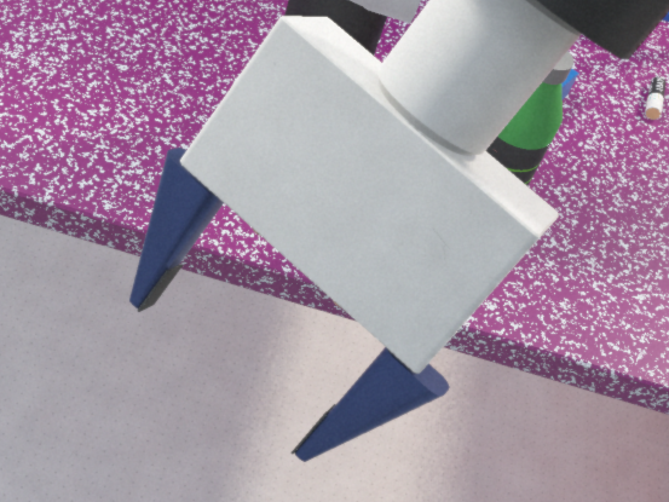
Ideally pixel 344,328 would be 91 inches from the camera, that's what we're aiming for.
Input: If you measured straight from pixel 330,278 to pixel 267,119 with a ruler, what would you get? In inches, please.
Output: Approx. 2.1 inches
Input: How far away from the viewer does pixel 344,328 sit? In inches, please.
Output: Approx. 69.9 inches
